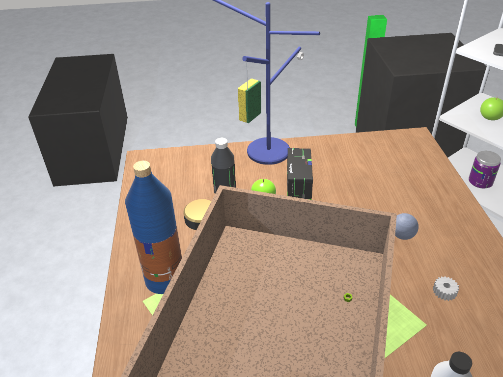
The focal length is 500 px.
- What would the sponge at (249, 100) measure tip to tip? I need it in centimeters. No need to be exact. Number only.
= 11
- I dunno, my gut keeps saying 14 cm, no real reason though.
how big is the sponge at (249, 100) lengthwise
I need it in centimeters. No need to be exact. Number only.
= 11
